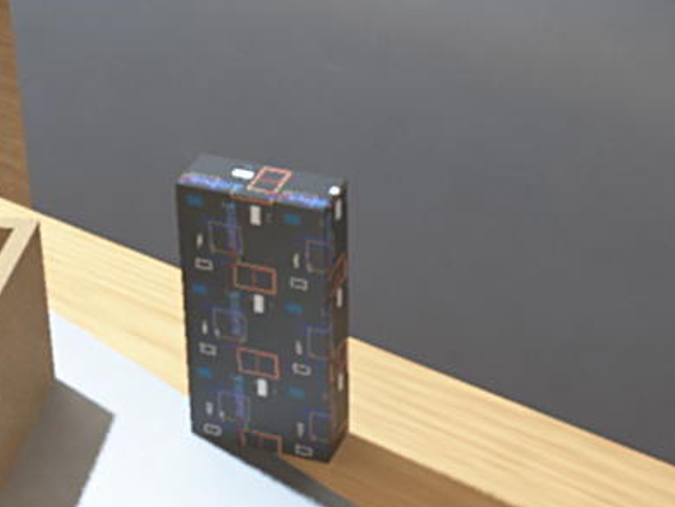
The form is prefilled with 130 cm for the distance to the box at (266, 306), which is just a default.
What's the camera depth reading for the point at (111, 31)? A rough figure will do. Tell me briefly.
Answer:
Approximately 163 cm.
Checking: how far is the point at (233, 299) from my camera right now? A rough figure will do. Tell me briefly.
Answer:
It's roughly 115 cm from the lens.
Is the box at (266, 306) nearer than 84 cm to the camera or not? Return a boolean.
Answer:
False
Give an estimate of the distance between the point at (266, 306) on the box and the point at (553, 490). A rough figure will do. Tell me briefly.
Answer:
Roughly 20 cm in a straight line.
